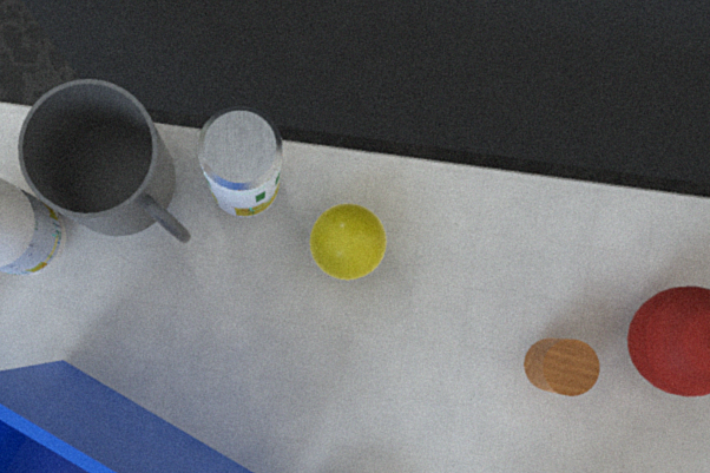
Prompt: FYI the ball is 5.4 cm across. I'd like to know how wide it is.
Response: 5.4 cm

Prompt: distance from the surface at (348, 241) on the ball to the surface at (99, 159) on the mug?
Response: It comes to 20.8 cm.

